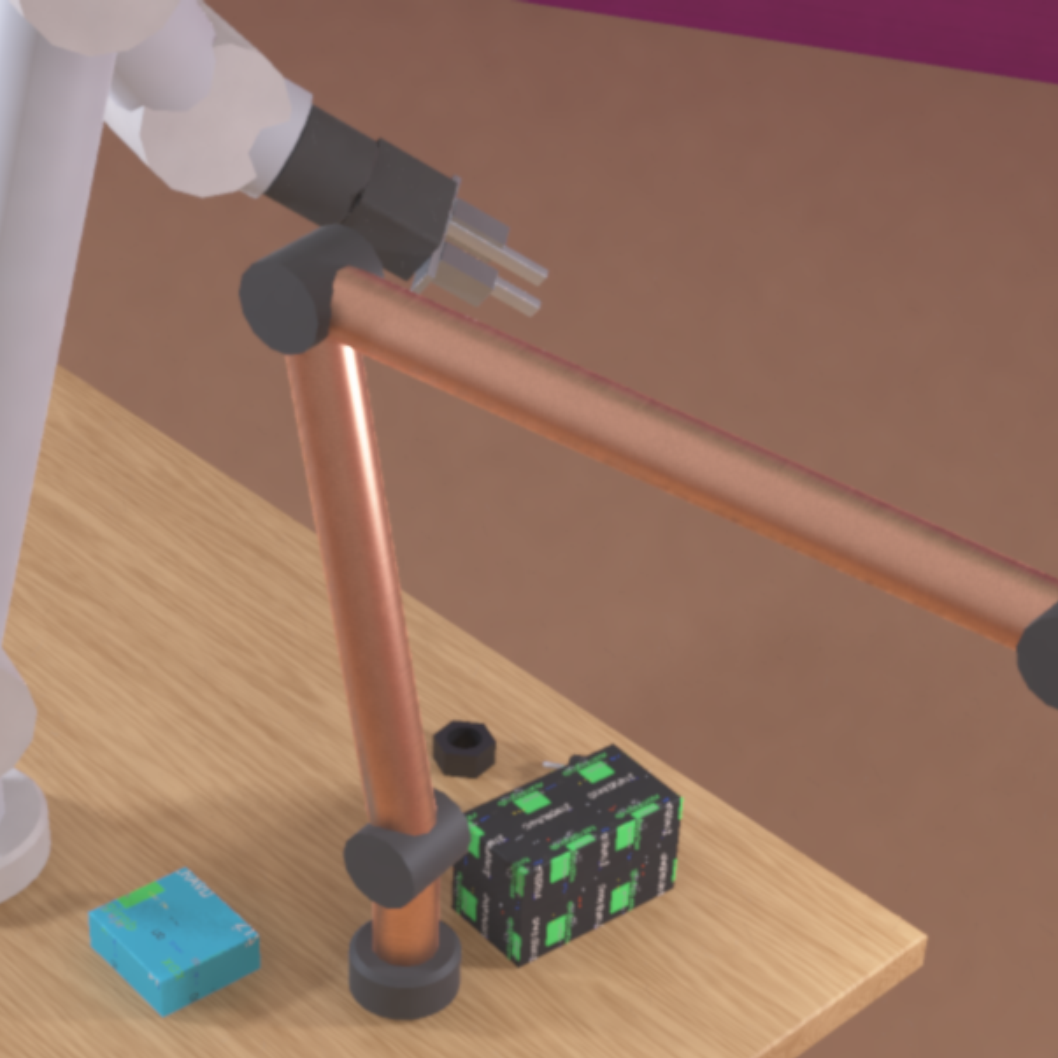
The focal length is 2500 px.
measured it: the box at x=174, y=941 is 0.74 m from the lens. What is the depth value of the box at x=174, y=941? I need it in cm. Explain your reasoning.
Depth ~ 74.0 cm (given)
So the depth is 74.0 cm.
